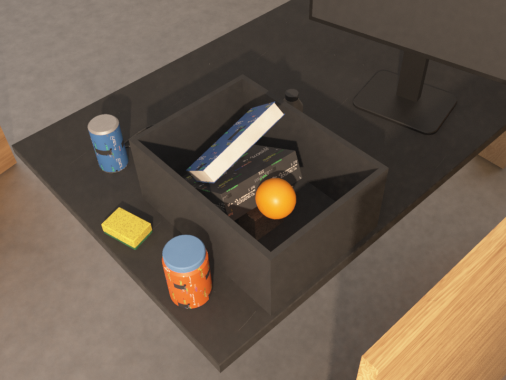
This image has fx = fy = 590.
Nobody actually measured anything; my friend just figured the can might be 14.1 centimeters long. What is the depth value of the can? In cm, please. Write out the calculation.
Physical size ≈ 13.1 cm
Edges: (100, 115), (115, 172)
Size in pixels = √((115 - 100)² + (172 - 115)²) = 59 px
Distance from the camera = focal length × physical size / size in pixels = 590 × 13.1 / 59 = 131.0 cm
